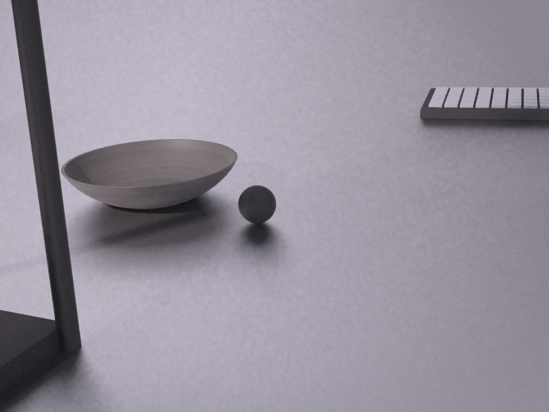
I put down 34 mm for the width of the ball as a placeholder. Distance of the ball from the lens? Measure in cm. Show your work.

Physical size ≈ 3.2 cm
Edge pixels: (243, 217), (270, 190)
Size in pixels = sqrt((270 - 243)^2 + (217 - 190)^2) = 38 px
Focal length ≈ 890 px
Depth = focal length * physical size / size in pixels = 890 * 3.2 / 38 = 74.9 cm
